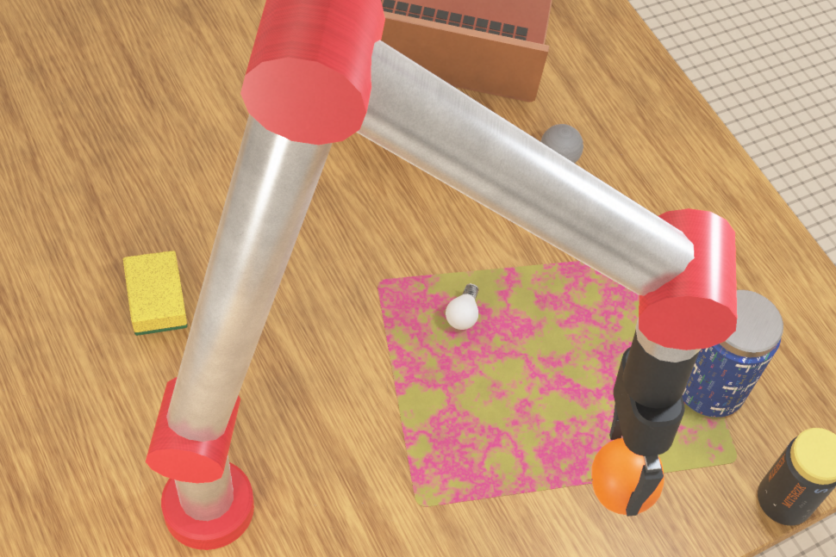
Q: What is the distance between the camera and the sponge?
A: Approximately 4.4 feet
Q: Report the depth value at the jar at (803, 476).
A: Approximately 4.1 feet
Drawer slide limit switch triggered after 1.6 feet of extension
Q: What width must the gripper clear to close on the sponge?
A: Approximately 0.2 feet
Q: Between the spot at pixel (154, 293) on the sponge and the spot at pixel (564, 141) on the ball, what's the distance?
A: Approximately 1.8 feet
